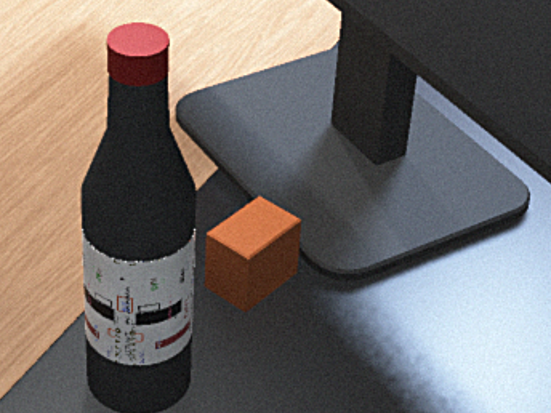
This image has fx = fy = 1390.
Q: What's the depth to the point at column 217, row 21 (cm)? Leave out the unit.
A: 110.5
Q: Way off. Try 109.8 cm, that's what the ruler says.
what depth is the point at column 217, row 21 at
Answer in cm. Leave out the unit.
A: 109.8
